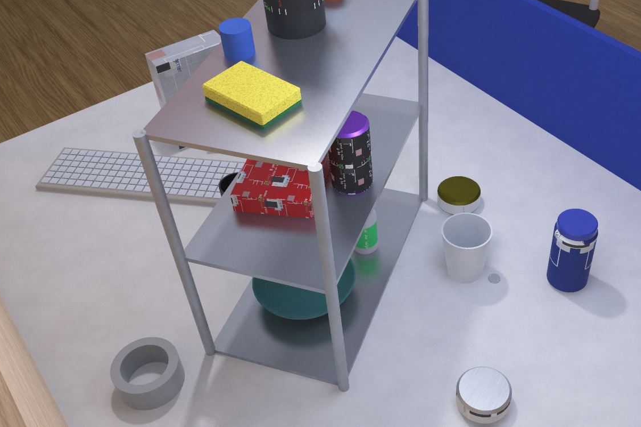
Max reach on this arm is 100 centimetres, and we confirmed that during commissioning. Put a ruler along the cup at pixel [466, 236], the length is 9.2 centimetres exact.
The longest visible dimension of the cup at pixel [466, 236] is 9.2 centimetres.
